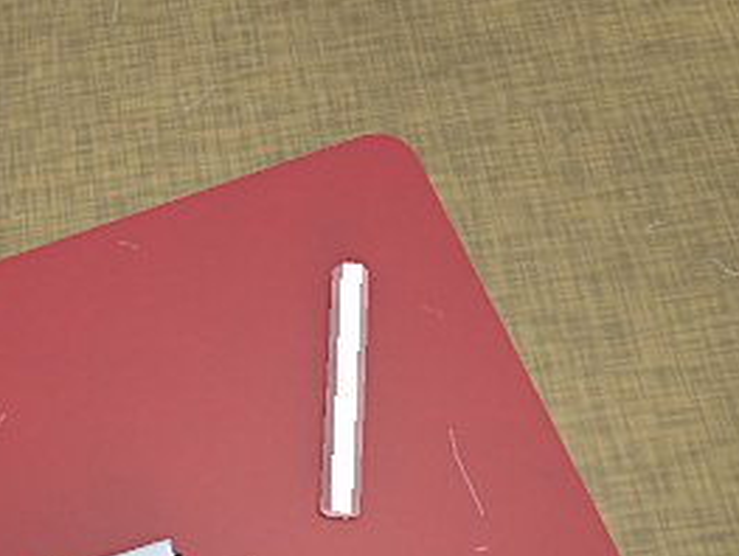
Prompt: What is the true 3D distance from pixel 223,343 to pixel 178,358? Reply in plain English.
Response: The distance is about 1 cm.

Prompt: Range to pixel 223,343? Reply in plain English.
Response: That's 20.4 cm.

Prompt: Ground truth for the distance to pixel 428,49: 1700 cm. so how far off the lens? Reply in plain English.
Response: Roughly 24.3 cm. The 1700 cm figure must have the wrong number or unit.

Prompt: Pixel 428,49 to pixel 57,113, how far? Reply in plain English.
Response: Looks like 9.3 cm.

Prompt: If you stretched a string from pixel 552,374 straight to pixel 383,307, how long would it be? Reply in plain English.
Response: 3.8 cm or so.

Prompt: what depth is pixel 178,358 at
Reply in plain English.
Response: Its depth is about 20.2 cm.

